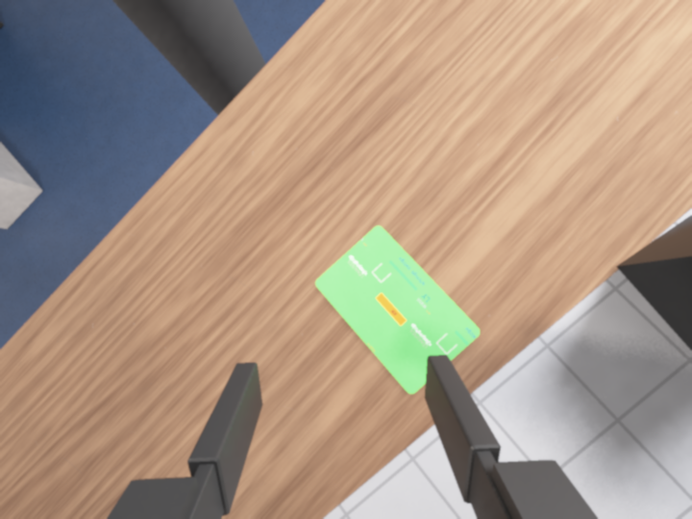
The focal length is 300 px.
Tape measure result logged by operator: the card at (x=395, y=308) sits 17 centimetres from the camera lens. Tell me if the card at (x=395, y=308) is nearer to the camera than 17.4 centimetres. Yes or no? Yes.
